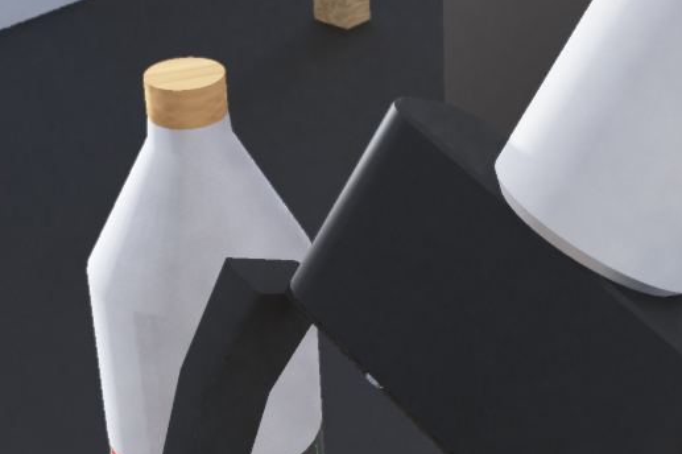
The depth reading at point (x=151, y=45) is 377.5 centimetres.
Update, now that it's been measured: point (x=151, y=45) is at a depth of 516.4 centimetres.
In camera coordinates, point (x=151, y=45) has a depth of 516.4 centimetres.
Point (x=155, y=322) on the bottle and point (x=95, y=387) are 272.7 centimetres apart.
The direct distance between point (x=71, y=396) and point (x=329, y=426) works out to 54.6 centimetres.
